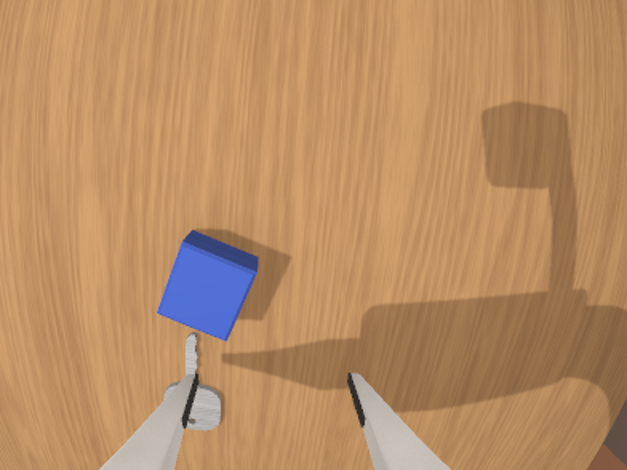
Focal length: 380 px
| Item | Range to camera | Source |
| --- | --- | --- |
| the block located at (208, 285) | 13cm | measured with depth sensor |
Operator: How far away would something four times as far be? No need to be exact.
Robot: 52cm.
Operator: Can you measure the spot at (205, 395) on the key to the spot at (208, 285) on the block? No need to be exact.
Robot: Approx. 7cm.
